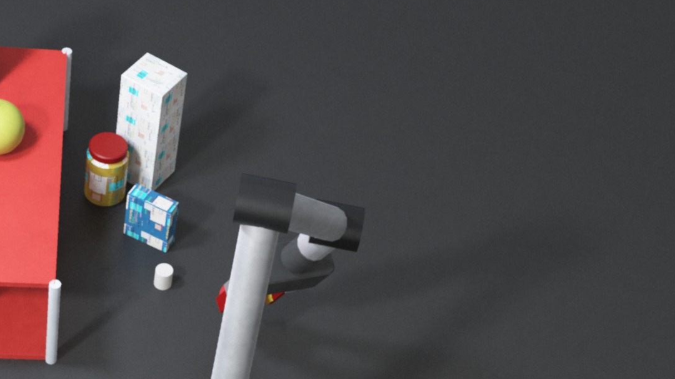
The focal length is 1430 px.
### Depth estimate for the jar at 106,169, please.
7.3 ft

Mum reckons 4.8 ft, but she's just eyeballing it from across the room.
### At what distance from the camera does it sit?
7.3 ft

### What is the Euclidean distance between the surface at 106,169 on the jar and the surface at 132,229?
0.3 ft

